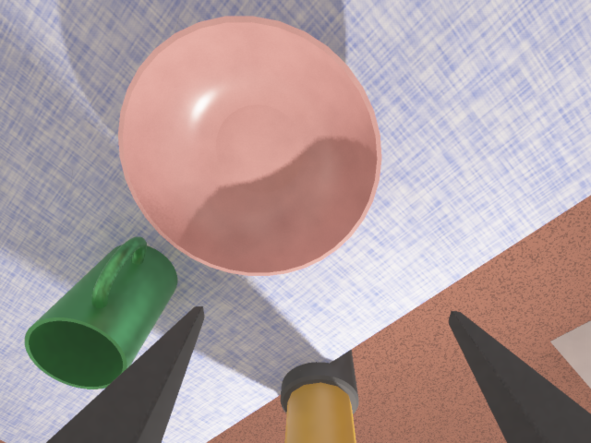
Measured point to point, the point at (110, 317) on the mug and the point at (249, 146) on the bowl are 16.2 cm apart.
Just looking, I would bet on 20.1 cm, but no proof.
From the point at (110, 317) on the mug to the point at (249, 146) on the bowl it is 16.2 cm.
